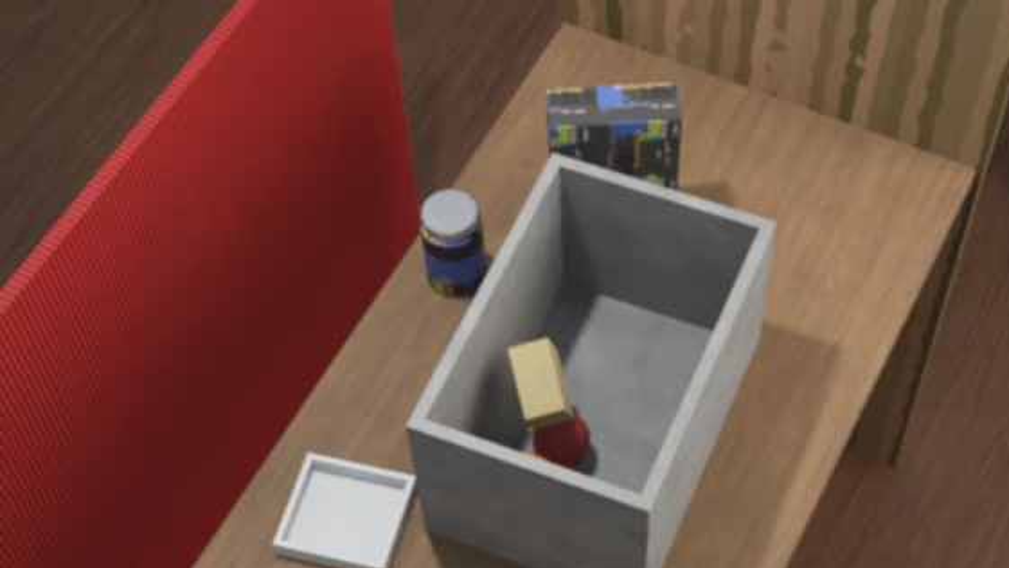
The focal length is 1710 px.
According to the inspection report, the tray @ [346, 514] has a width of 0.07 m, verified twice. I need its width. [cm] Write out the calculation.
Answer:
Real size ≈ 7.0 cm, as given
Answer: 7.0 cm
